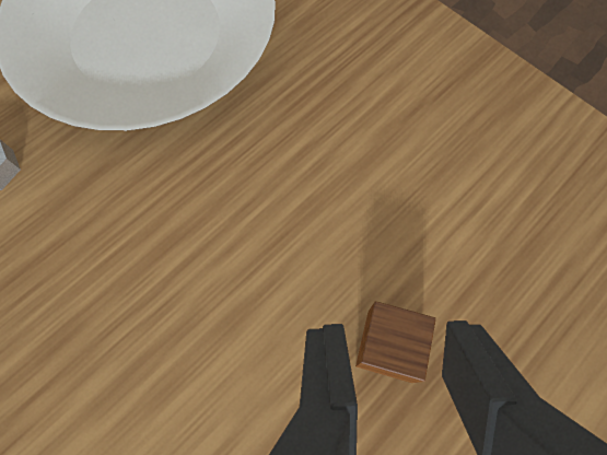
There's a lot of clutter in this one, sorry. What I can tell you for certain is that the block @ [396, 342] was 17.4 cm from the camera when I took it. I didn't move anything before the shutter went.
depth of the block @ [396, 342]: 17.4 cm
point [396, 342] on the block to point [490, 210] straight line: 8.7 cm
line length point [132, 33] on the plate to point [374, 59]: 13.5 cm
